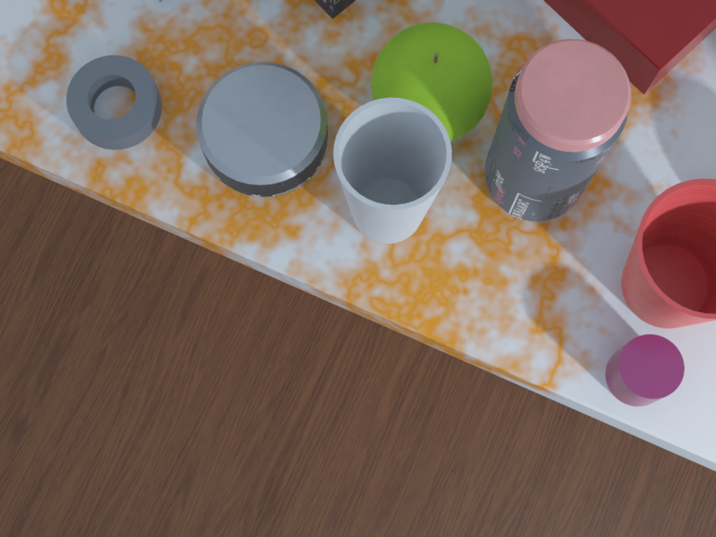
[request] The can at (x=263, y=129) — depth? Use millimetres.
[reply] Along the camera's viewing axis, the can at (x=263, y=129) is 733 mm out.
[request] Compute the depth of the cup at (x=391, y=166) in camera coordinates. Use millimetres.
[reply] The camera depth at the cup at (x=391, y=166) is 739 mm.
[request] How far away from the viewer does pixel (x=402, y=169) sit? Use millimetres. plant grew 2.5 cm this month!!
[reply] The camera sees pixel (x=402, y=169) at a depth of 739 mm.
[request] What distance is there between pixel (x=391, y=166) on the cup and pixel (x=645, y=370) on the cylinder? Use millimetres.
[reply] The vector from pixel (x=391, y=166) on the cup to pixel (x=645, y=370) on the cylinder has a length of 206 mm.
